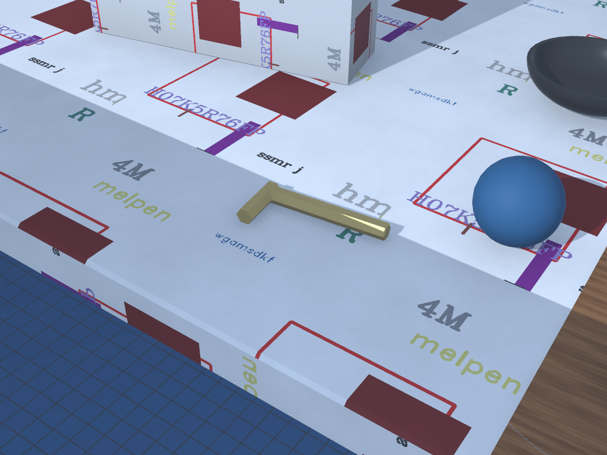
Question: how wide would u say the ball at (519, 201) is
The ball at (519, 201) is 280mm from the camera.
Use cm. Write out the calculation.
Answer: Distance from the camera: about 28.0 cm (given)
Edge pixels: (486, 169), (551, 233)
Size in pixels = sqrt((551 - 486)^2 + (233 - 169)^2) = 91 px
Focal length: about 780 px
Physical size = distance from the camera * size in pixels / focal length = 28.0 * 91 / 780 = 3.3 cm
